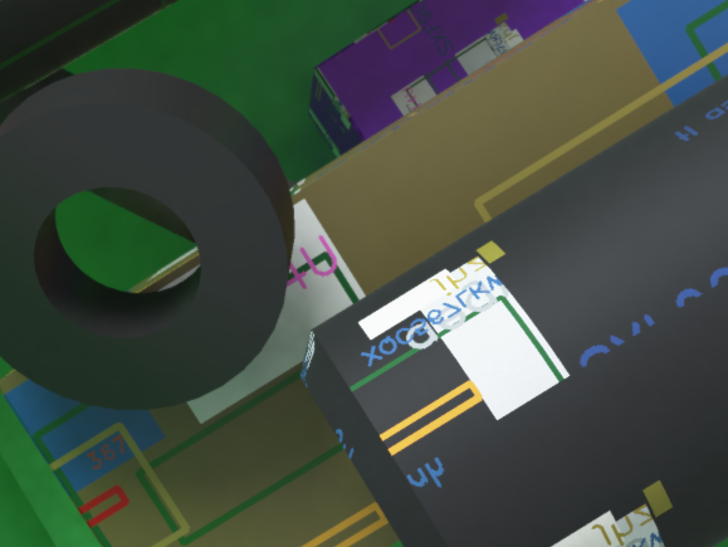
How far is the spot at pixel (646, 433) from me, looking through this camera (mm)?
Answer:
238 millimeters
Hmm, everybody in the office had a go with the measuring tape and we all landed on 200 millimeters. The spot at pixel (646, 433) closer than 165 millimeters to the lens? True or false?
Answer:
False
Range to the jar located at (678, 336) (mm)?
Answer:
200 millimeters
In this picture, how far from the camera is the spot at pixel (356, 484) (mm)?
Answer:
264 millimeters
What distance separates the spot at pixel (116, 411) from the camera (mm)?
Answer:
262 millimeters
